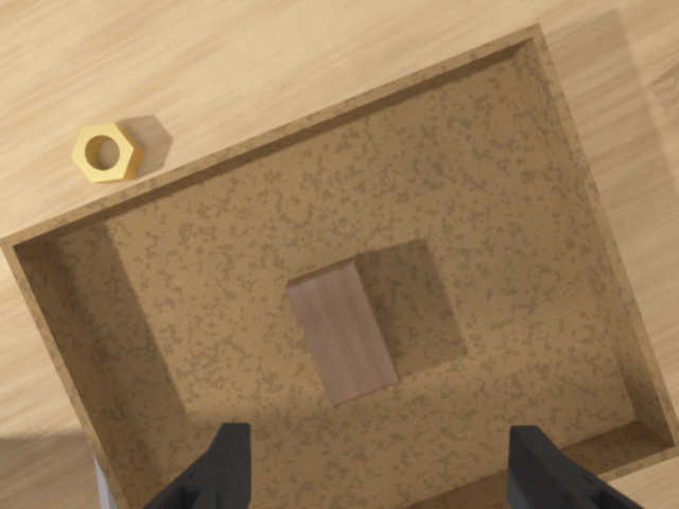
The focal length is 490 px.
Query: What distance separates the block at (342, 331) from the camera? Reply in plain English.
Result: Maybe 21.8 centimeters.
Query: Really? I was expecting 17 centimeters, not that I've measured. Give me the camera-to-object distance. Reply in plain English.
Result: I'd estimate 21.8 centimeters.
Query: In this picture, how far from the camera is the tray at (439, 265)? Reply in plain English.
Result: 24.3 centimeters, roughly.
